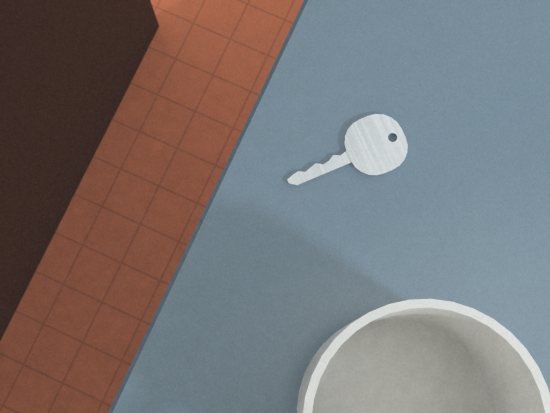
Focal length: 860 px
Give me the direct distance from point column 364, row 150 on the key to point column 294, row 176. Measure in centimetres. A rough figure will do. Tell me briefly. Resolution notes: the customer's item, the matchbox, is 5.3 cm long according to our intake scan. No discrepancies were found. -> Around 3 cm.
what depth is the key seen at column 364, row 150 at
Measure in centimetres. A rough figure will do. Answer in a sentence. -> The depth is 37 cm.
